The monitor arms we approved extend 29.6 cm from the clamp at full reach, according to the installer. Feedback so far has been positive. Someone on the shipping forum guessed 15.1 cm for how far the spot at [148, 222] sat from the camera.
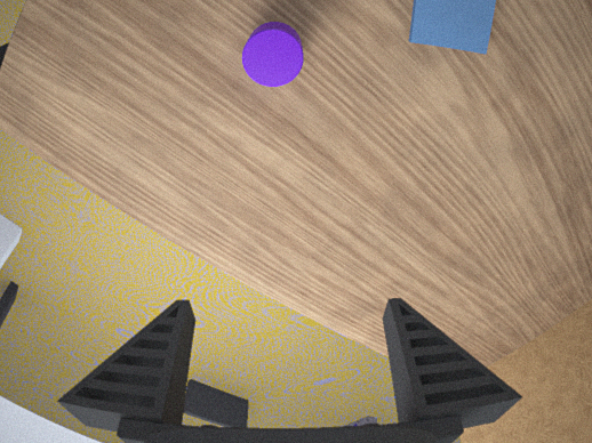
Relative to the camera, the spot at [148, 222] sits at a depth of 41.9 cm.
